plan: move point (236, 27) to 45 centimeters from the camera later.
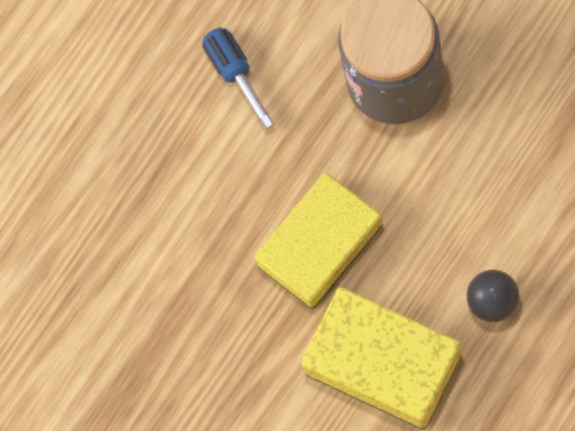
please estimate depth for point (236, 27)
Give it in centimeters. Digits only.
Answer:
321
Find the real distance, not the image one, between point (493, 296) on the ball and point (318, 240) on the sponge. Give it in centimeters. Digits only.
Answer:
15
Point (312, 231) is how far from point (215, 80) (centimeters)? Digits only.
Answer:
16
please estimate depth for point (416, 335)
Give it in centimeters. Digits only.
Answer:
309
